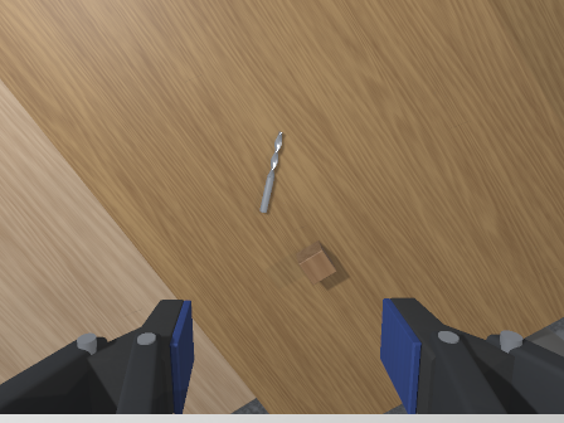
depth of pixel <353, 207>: 14.4 inches
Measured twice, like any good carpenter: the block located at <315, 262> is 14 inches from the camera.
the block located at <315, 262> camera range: 14 inches
